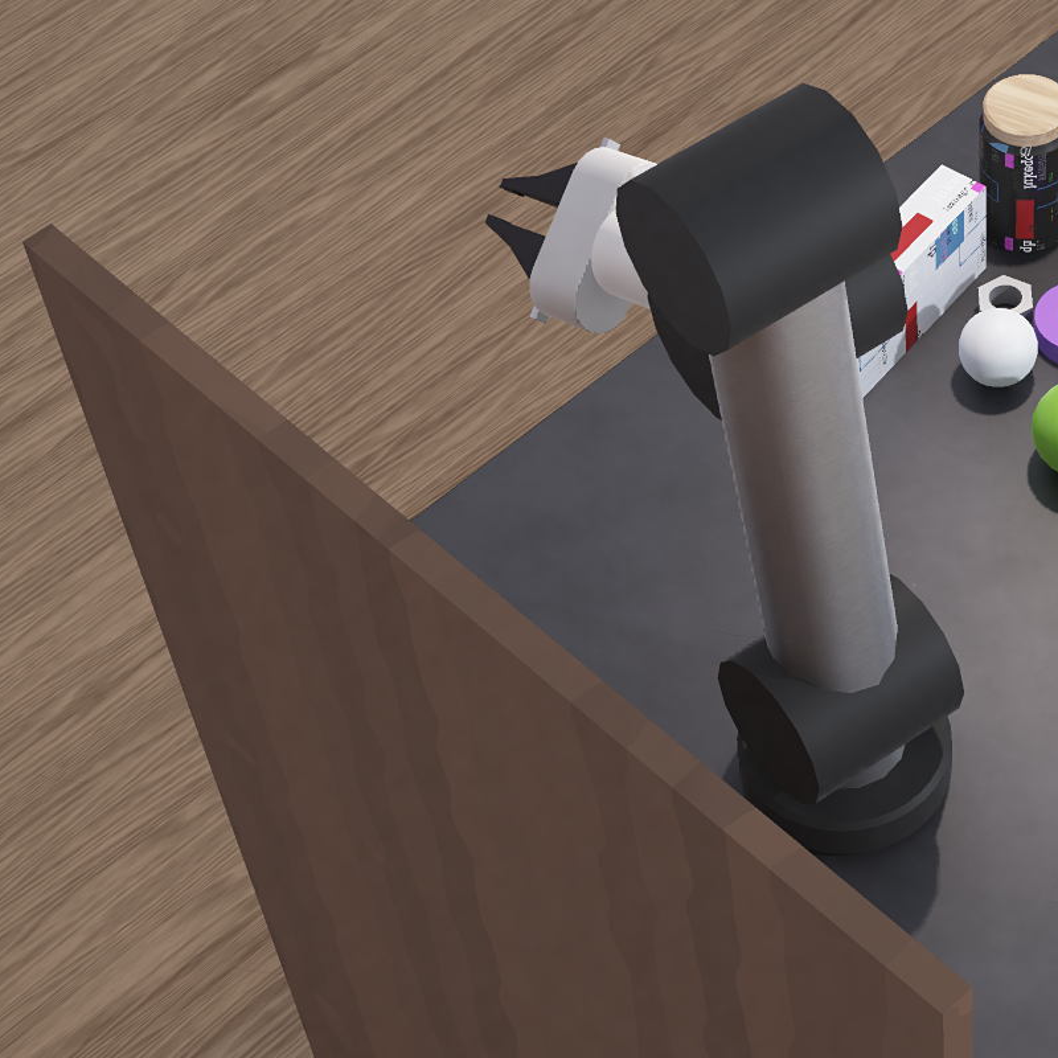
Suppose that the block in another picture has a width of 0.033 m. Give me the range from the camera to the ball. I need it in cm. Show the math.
True size ≈ 5.4 cm
Opposite edges: (959, 347), (1036, 347)
Size in pixels = 1036 − 959 = 77 px
Focal length ≈ 3080 px
Distance from the camera = focal length × true size / size in pixels = 3080 × 5.4 / 77 = 216.0 cm
